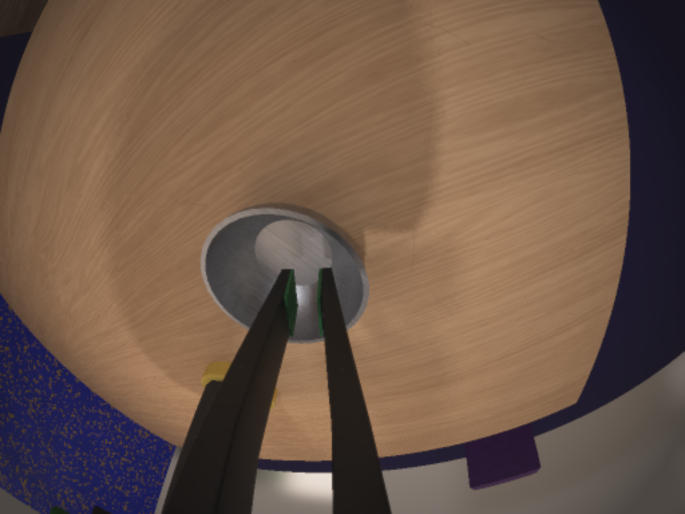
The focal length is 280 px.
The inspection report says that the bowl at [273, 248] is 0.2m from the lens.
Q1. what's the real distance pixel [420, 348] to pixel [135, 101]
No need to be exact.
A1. approximately 0.33m

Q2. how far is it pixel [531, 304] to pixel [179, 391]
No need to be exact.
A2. approximately 0.55m

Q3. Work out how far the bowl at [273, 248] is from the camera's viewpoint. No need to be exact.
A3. 0.2m

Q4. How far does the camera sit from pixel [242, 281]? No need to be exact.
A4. approximately 0.2m

